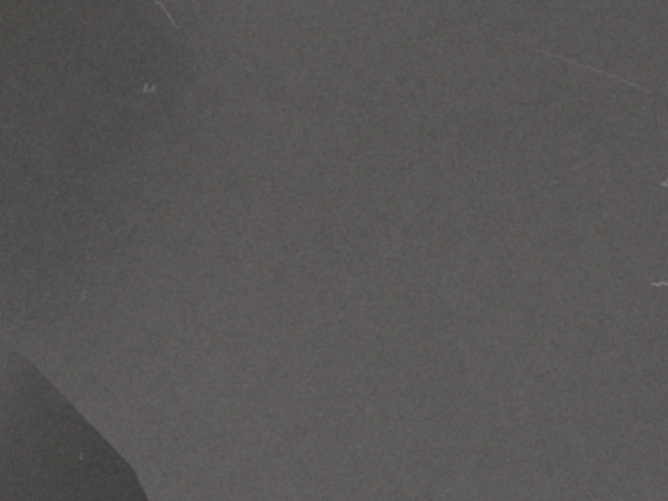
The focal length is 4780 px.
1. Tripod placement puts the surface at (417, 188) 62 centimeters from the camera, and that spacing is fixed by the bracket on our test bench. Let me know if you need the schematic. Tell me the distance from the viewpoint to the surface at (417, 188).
The surface at (417, 188) has a depth from the camera of 62 centimeters.
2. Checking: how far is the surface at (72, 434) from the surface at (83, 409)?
The vector from the surface at (72, 434) to the surface at (83, 409) has a length of 17.8 centimeters.
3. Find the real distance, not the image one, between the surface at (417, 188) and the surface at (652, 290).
In the real scene, the surface at (417, 188) and the surface at (652, 290) are separated by 3.4 centimeters, point to point.
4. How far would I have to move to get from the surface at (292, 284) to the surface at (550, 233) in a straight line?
From the surface at (292, 284) to the surface at (550, 233) it is 3.4 centimeters.
